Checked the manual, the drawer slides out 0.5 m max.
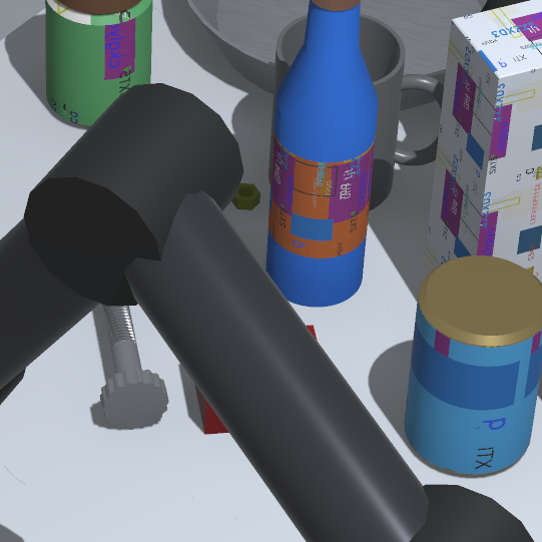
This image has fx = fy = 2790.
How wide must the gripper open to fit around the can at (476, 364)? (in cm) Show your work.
Depth ≈ 156.2 cm
Endpoints: (411, 357), (540, 373)
Size in the image = √((540 − 411)² + (373 − 357)²) = 130 px
Actual size = depth × size in the image / focal length = 156.2 × 130 / 2790 = 7.3 cm
